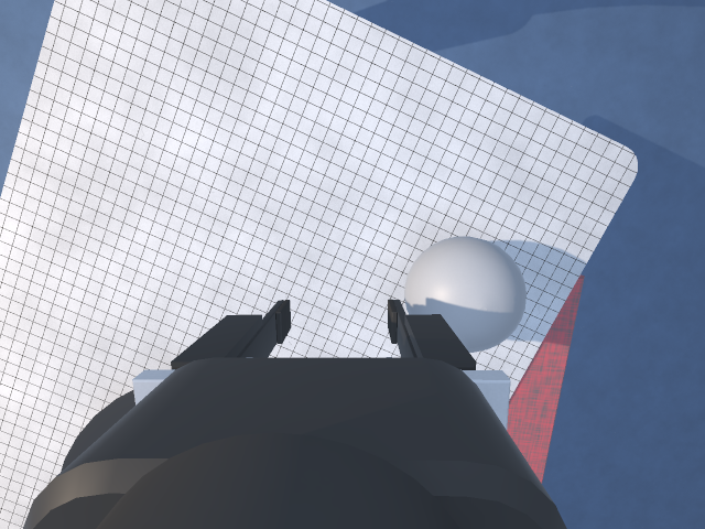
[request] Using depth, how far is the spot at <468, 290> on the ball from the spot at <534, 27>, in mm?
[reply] 948
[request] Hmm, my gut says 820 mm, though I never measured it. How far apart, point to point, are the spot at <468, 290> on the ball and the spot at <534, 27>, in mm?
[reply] 948
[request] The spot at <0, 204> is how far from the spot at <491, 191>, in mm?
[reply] 326
